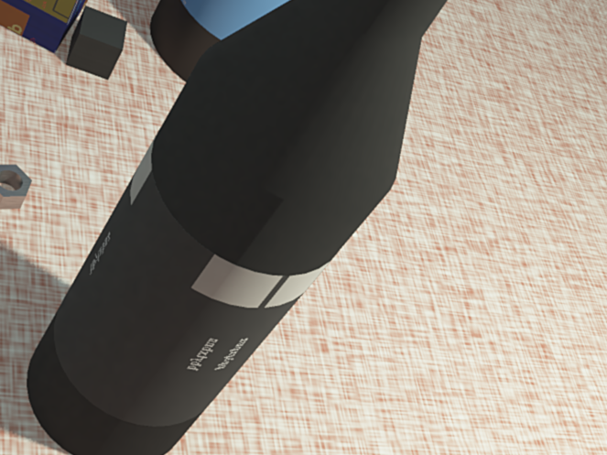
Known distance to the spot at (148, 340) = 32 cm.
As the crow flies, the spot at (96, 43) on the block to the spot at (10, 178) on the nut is 8.5 cm.
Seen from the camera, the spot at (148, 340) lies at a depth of 32 cm.
